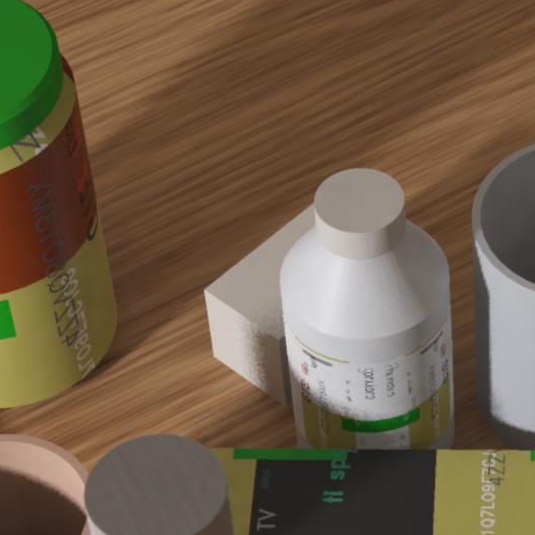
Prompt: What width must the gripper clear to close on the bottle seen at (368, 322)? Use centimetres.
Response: 5.7 cm

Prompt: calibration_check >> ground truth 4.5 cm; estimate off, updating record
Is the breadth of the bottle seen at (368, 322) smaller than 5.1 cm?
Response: Yes

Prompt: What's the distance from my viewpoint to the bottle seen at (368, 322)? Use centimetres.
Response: 67.3 cm

